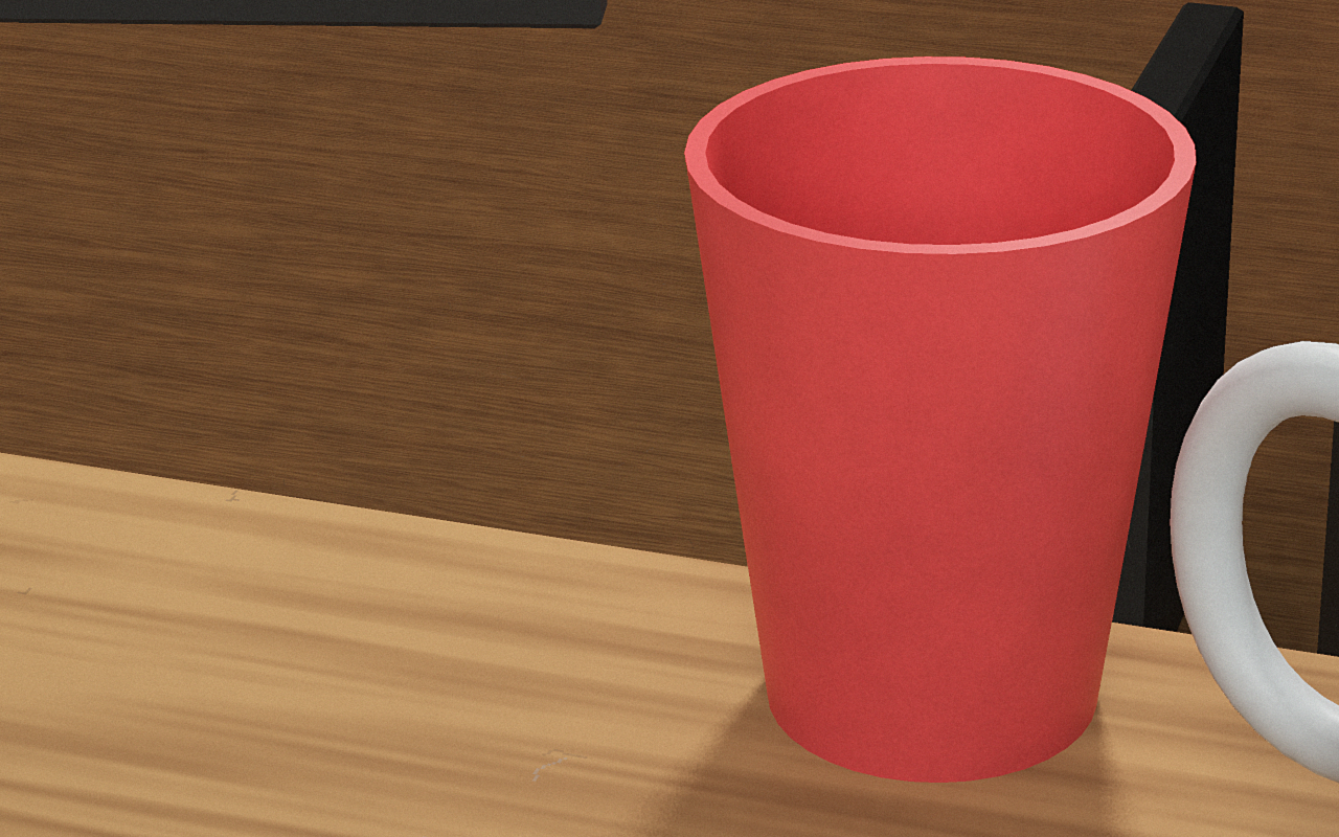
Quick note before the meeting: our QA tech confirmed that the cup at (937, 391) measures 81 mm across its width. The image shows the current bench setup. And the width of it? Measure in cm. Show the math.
Real span: about 8.1 cm (from the question)
There's nothing to calculate: the width is 8.1 cm.
